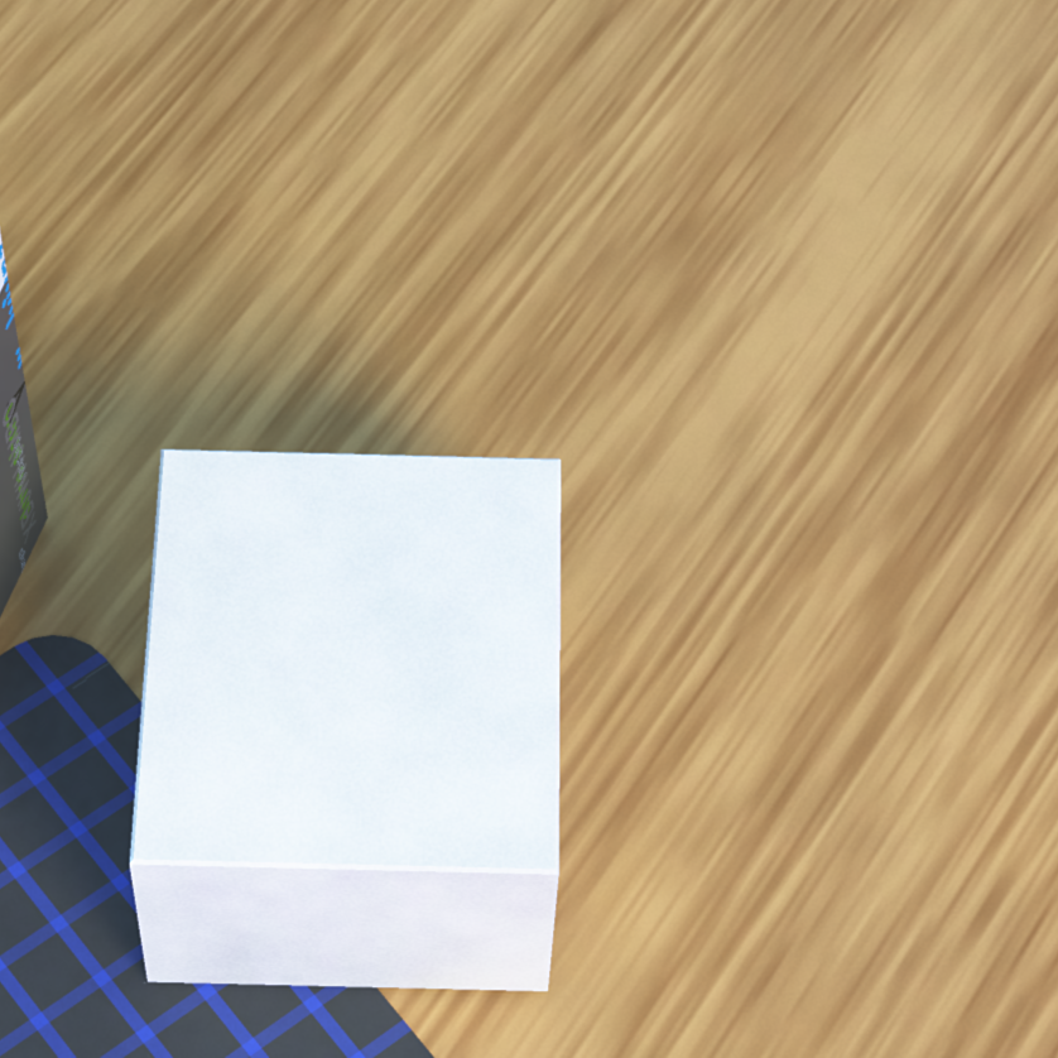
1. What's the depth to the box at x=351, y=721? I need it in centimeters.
About 74.5 cm.
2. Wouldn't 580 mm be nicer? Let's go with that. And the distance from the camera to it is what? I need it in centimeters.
About 74.5 cm.
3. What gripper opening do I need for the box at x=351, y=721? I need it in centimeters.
About 9 cm.
